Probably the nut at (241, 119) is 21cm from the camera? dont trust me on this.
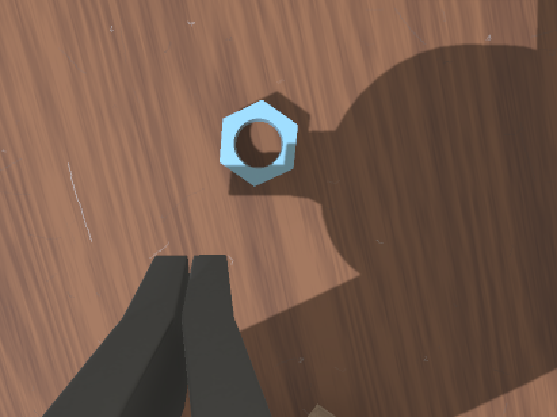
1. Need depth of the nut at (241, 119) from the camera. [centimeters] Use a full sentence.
The nut at (241, 119) has a depth from the camera of 16.2cm.
